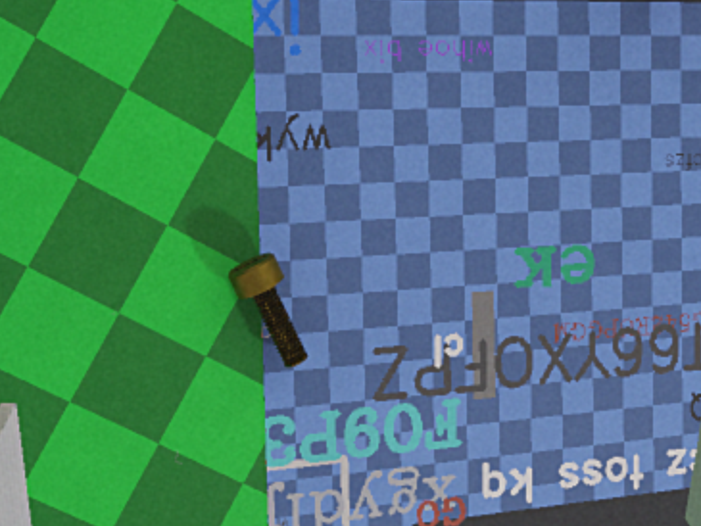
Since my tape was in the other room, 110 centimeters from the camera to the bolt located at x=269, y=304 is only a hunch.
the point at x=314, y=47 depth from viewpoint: 19.7 centimeters.
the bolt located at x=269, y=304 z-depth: 19.3 centimeters.
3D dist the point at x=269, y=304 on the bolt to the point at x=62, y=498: 6.2 centimeters.
